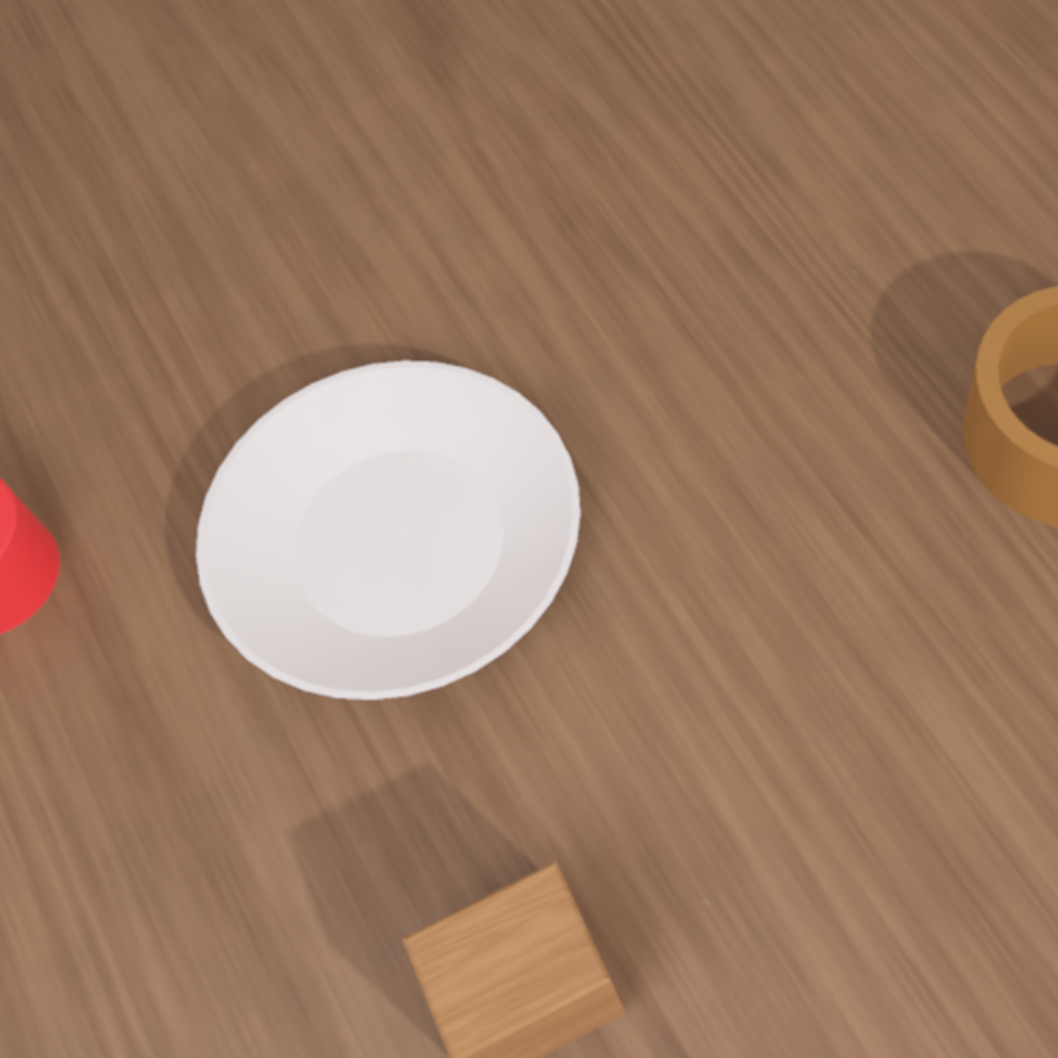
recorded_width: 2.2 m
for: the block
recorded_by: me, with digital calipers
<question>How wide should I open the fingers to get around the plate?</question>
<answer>6.2 in</answer>
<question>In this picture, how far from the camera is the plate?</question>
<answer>25.3 in</answer>
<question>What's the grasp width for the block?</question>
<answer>I think there's been a mix-up: it looks like 2.2 in, not 2.2 m.</answer>
